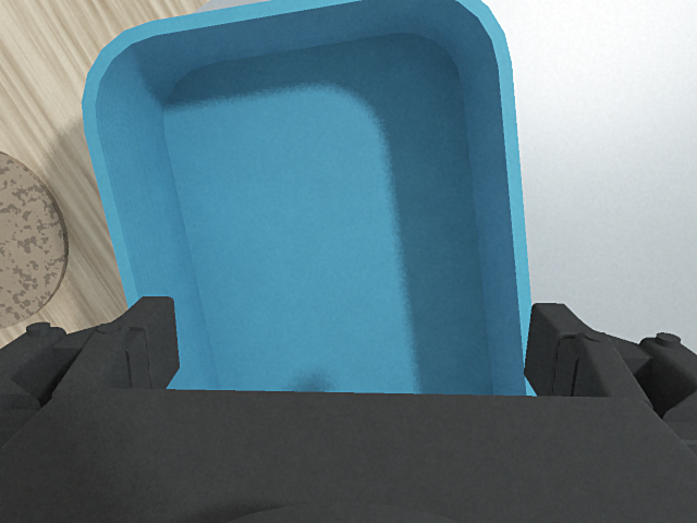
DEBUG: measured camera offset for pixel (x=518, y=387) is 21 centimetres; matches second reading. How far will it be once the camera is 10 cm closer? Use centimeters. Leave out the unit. 11
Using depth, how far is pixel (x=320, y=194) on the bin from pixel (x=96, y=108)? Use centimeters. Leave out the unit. 10.2
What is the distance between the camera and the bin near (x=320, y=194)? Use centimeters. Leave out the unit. 24.9
